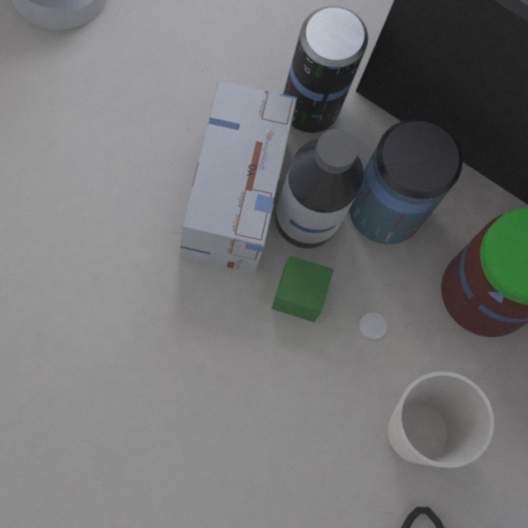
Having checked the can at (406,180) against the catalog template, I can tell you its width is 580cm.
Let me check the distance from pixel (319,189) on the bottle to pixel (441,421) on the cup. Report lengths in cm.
22.8cm
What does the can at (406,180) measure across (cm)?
Roughly 6.5cm. The 580cm figure must have the wrong number or unit.
